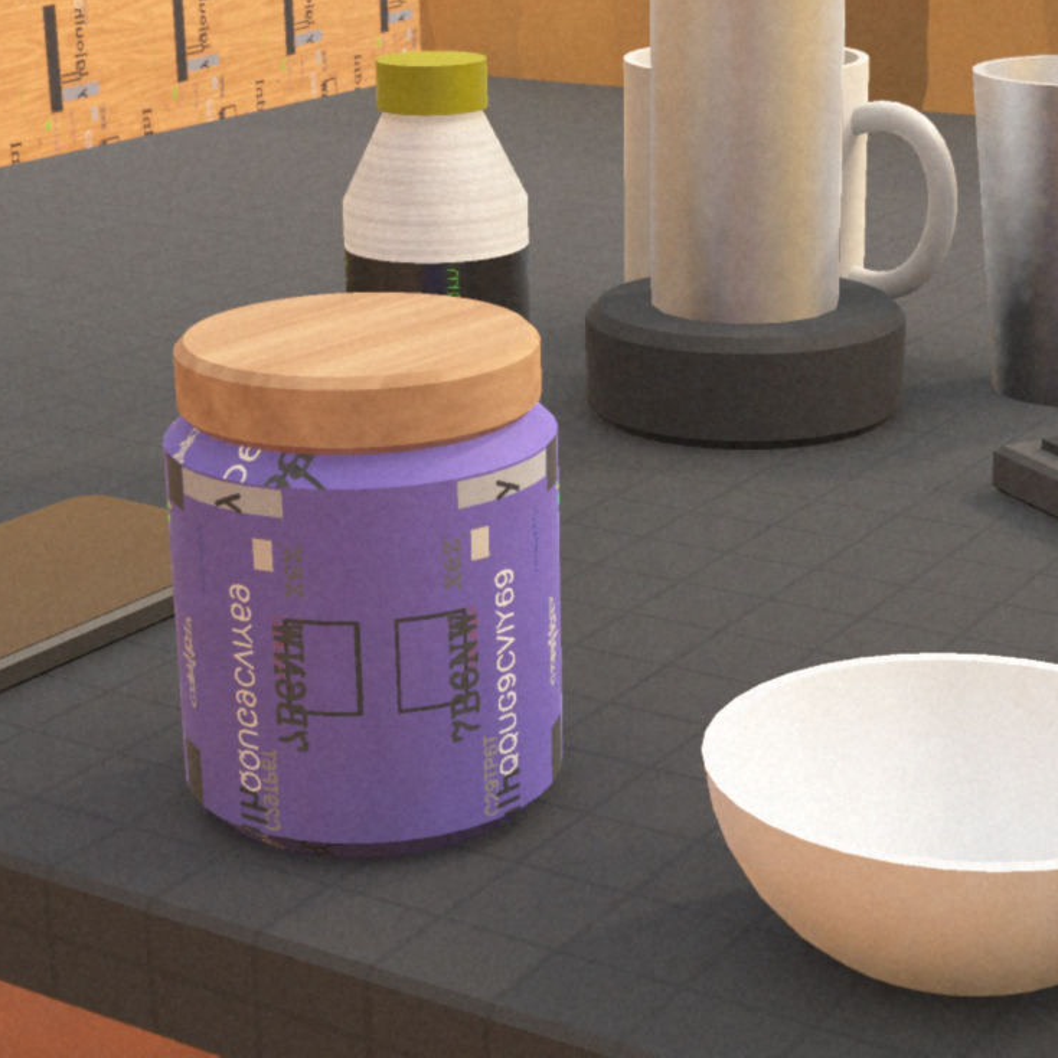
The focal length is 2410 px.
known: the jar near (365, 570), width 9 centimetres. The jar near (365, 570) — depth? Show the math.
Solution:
Physical size = 9.0 cm (your figure)
Edge pixels: (173, 579), (558, 570)
Size in the image = sqrt((558 - 173)^2 + (579 - 570)^2) = 385 px
Depth = focal length * physical size / size in the image = 2410 * 9.0 / 385 = 56.3 cm
